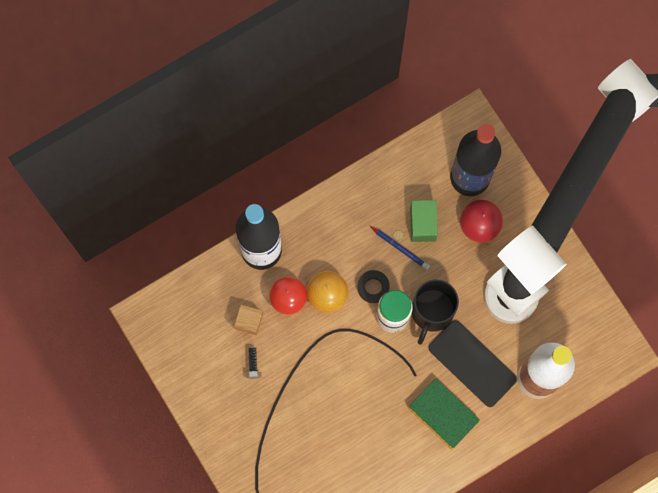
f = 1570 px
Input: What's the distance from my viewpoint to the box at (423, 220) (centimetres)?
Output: 288 centimetres
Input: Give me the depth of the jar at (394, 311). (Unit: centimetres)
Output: 278 centimetres
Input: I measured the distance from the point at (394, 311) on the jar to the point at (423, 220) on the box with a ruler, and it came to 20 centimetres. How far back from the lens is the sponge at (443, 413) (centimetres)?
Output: 281 centimetres
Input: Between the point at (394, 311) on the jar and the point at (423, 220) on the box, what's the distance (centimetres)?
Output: 20 centimetres
